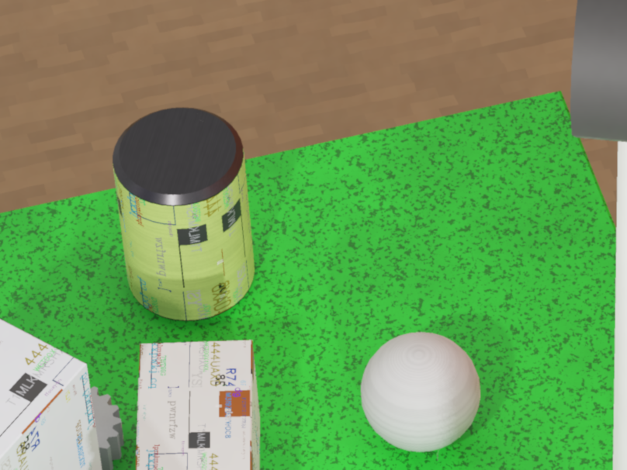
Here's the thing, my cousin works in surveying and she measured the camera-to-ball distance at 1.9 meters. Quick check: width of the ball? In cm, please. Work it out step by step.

Distance from the camera = 190.0 cm (your figure)
Endpoints: (378, 349), (462, 433)
Size in the image = √((462 - 378)² + (433 - 349)²) = 119 px
Focal length ≈ 3970 px
Physical size = distance from the camera · size in the image / focal length = 190.0 · 119 / 3970 = 5.7 cm
